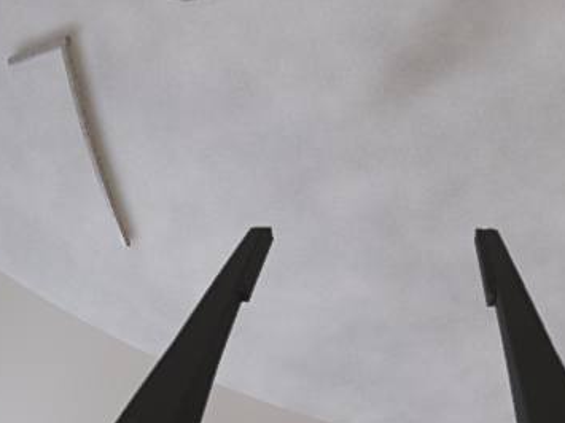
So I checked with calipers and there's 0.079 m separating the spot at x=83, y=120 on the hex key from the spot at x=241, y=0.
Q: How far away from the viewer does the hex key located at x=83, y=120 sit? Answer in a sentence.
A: The camera is 0.177 m from the hex key located at x=83, y=120.
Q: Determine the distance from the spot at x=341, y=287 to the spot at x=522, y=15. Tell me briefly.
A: 0.133 m
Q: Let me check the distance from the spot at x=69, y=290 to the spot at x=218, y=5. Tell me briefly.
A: Straight line: 0.156 m.
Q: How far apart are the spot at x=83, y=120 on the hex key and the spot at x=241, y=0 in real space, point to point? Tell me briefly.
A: It's 0.079 m.
